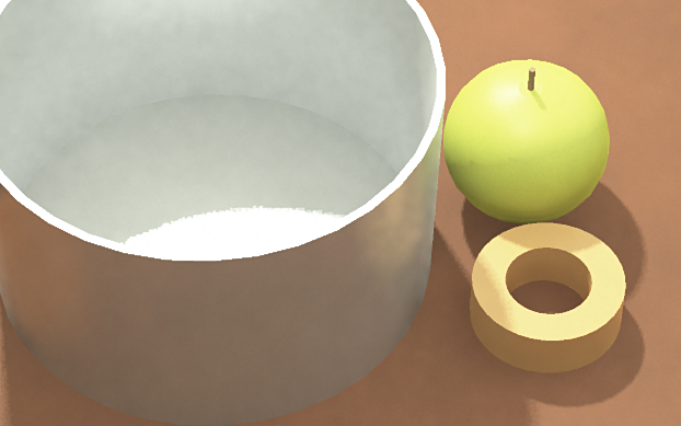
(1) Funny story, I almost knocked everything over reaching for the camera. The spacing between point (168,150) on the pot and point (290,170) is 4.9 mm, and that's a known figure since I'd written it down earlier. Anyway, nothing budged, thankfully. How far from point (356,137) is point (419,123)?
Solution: 6.1 centimeters
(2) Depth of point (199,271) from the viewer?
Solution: 90.1 centimeters
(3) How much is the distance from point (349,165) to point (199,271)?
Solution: 16 centimeters
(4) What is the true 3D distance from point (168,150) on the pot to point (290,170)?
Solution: About 4.9 centimeters, going by the photo. Is 4.9 mm a typo?
